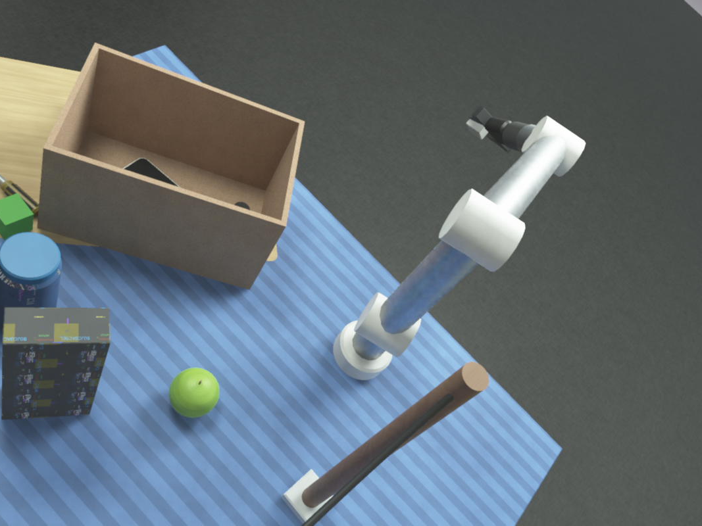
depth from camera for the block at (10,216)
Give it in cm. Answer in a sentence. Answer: The range from the camera to the block at (10,216) is 89 centimeters.
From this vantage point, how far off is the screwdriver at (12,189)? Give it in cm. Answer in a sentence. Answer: The screwdriver at (12,189) is at a depth of 93.3 centimeters.
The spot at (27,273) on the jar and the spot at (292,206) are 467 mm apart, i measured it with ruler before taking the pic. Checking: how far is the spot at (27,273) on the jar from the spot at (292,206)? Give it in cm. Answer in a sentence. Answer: In the real scene, the spot at (27,273) on the jar and the spot at (292,206) are separated by 46.7 centimeters, point to point.
